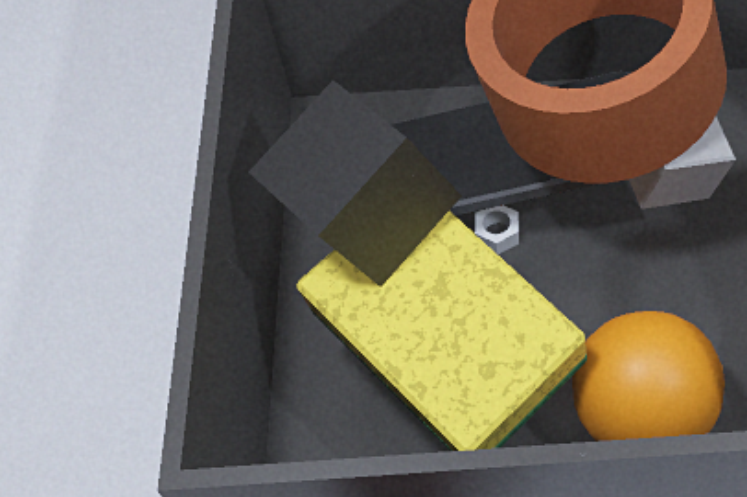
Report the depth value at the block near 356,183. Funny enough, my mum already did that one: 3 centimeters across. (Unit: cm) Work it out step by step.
Actual span = 3.0 cm (given)
Opposite edges: (313, 231), (400, 133)
Apparent span = sqrt((400 - 313)^2 + (231 - 133)^2) = 131 px
Focal length: about 1310 px
Distance from the camera = focal length * actual span / apparent span = 1310 * 3.0 / 131 = 30.0 cm
